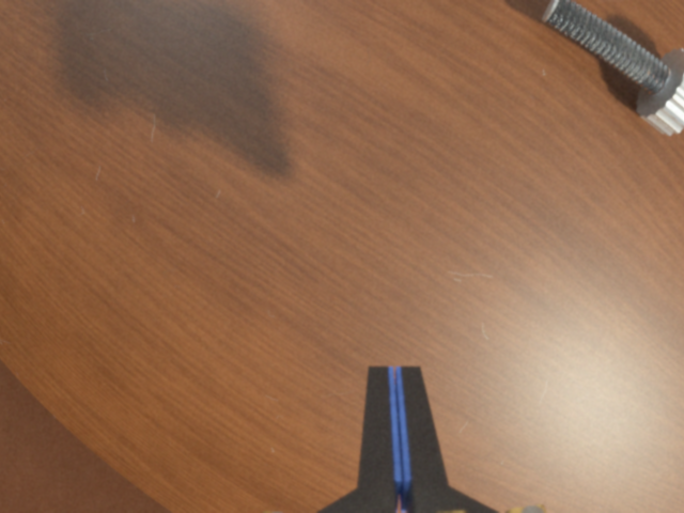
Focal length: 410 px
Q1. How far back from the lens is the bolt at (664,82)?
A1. Approximately 0.123 m.

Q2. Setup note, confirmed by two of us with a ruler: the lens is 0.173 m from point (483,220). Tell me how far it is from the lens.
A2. 0.173 m.

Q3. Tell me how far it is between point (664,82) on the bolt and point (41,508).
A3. Approximately 0.53 m.

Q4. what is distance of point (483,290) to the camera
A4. Approximately 0.179 m.

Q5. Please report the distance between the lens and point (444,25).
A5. Approximately 0.158 m.

